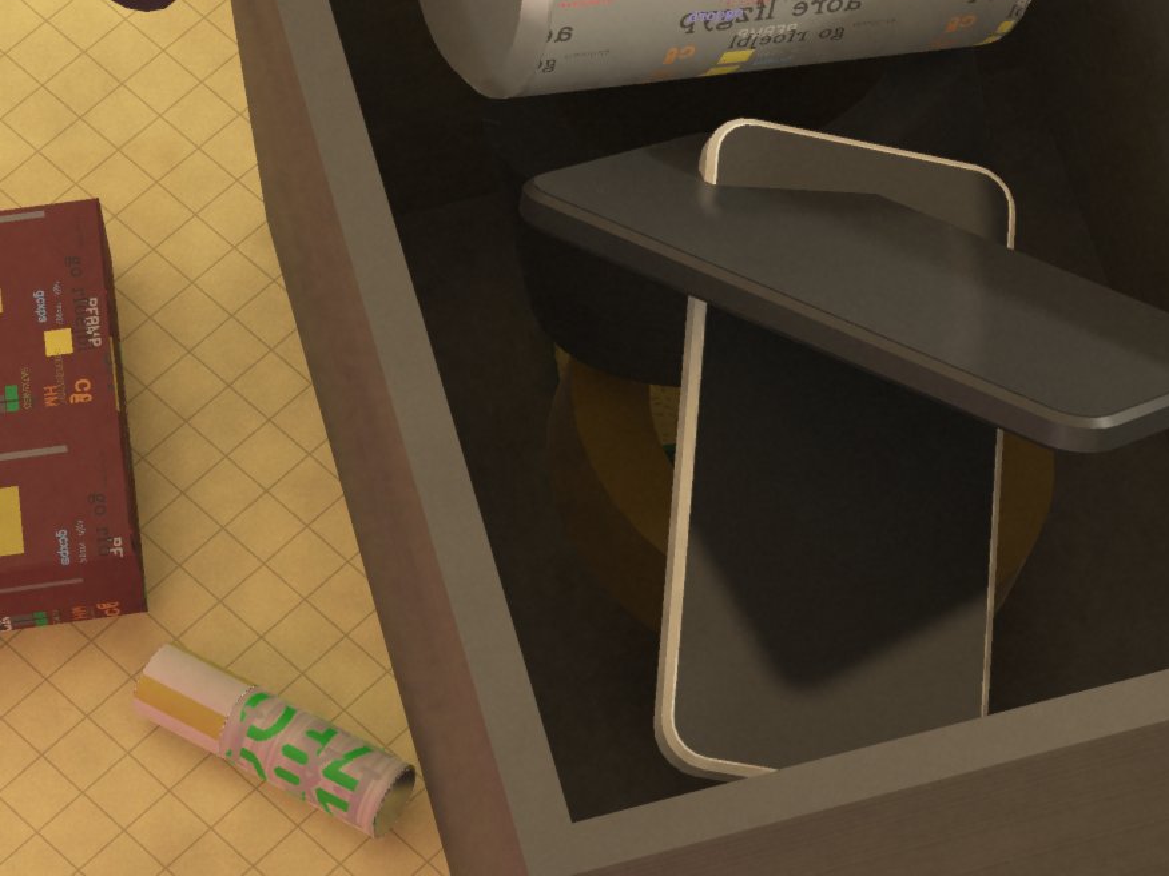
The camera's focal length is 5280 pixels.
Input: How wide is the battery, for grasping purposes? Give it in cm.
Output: 1.8 cm.
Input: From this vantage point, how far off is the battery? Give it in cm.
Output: 118.8 cm.
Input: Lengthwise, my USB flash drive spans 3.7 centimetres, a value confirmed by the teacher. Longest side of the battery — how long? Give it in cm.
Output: 6.7 cm.
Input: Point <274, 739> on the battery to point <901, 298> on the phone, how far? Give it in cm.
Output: 22.8 cm.
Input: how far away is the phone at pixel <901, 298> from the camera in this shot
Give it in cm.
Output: 103.6 cm.
